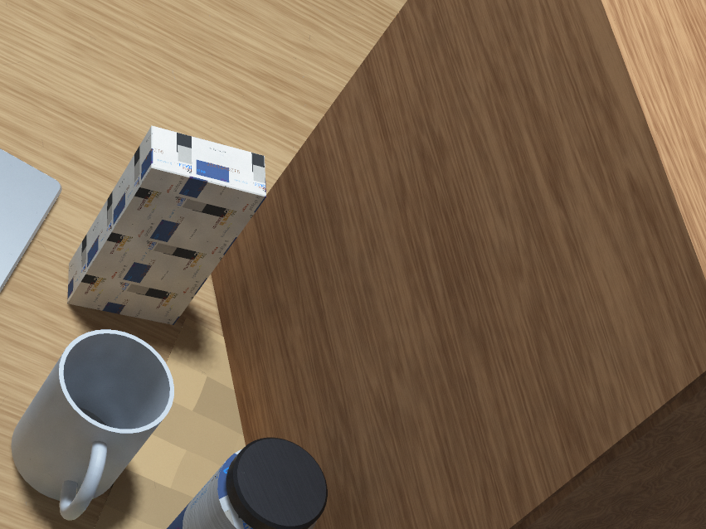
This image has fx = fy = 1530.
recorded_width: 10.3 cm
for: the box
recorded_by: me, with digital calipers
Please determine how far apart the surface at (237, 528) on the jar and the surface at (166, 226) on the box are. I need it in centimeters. 27.2 centimeters
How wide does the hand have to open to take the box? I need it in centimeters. 10.3 centimeters
